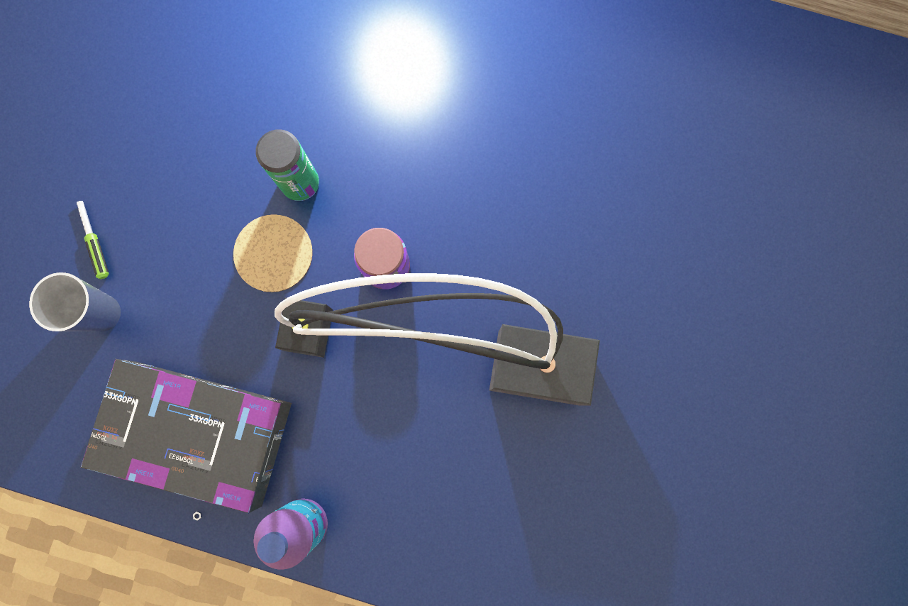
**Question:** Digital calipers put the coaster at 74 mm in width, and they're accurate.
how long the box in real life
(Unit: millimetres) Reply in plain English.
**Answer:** 157 mm.

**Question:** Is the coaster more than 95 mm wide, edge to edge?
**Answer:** nope

